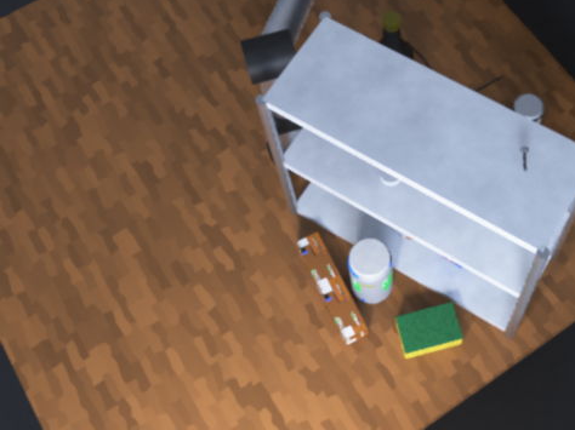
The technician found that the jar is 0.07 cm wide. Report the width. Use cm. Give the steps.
0.07 cm can't be right, so I'll go by the picture.
Depth ≈ 141.9 cm
Edge pixels: (350, 272), (391, 269)
Span in the image = √((391 - 350)² + (272 - 269)²) = 41 px
Focal length ≈ 890 px
True span = depth · span in the image / focal length = 141.9 · 41 / 890 = 6.5 cm
